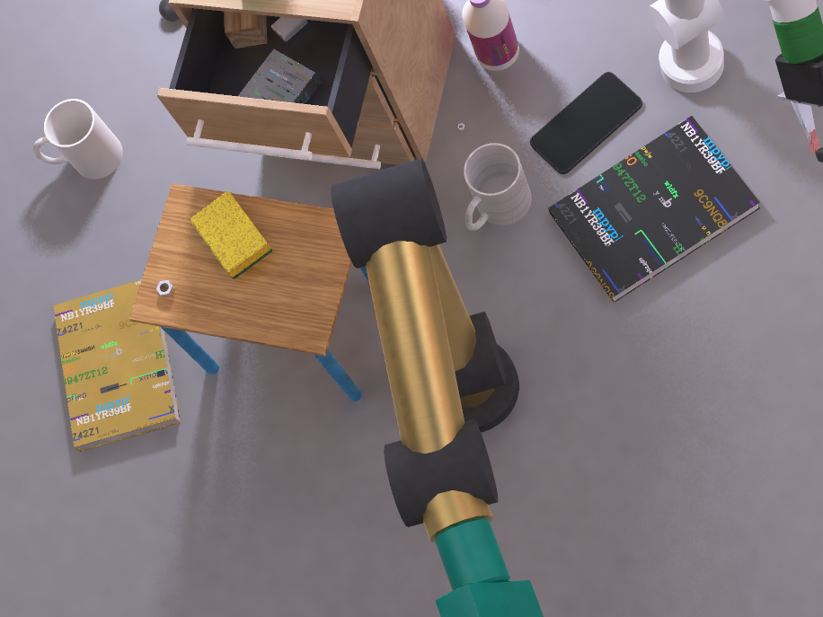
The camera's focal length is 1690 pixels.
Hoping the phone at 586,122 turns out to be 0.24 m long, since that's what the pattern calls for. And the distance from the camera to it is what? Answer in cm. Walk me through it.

Real size ~ 16.0 cm
Edge pixels: (544, 159), (626, 86)
Size in the image = sqrt((626 - 544)**2 + (159 - 86)**2) = 110 px
Distance = focal length * real size / size in the image = 1690 * 16.0 / 110 = 245.8 cm
